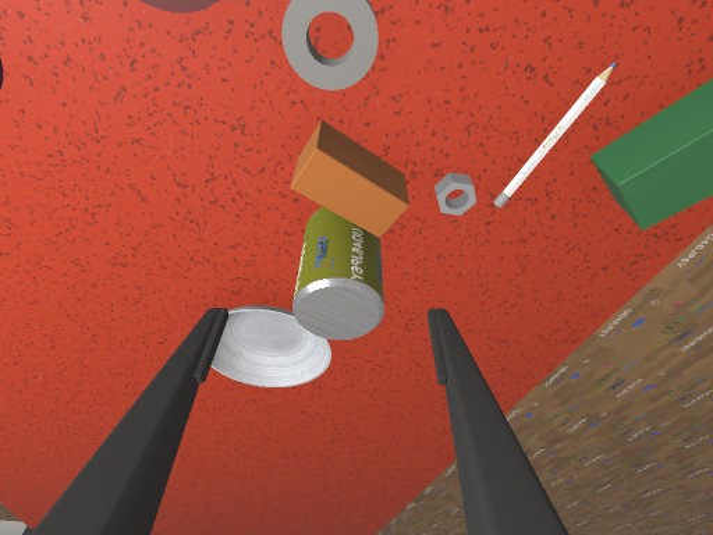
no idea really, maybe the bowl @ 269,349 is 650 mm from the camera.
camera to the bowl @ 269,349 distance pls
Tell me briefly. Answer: Looks like 517 mm.
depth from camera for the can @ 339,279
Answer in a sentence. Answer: It's about 284 mm away.
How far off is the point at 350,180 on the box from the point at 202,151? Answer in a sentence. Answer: I get 139 mm.
